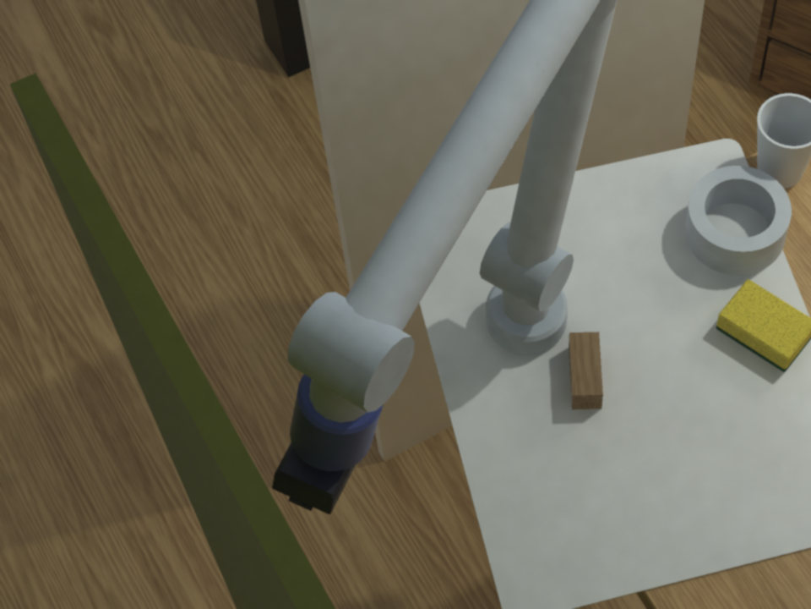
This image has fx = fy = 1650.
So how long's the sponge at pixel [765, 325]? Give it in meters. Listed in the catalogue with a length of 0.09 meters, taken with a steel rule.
Along its longest axis, the sponge at pixel [765, 325] measures 0.09 meters.

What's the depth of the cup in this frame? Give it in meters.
The cup has a depth from the camera of 1.82 meters.

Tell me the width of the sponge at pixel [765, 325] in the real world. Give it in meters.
The true width of the sponge at pixel [765, 325] is 0.06 meters.

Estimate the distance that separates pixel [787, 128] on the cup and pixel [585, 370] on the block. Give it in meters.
Measured point to point, pixel [787, 128] on the cup and pixel [585, 370] on the block are 0.38 meters apart.

